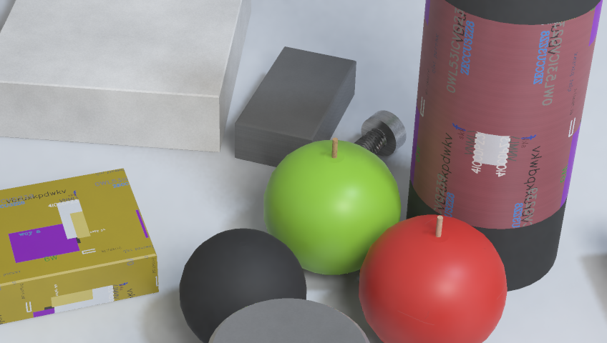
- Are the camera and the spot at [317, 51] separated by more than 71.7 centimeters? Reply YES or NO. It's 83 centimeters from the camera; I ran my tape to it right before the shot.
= YES.
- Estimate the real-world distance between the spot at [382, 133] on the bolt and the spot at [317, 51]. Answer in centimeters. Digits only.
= 11
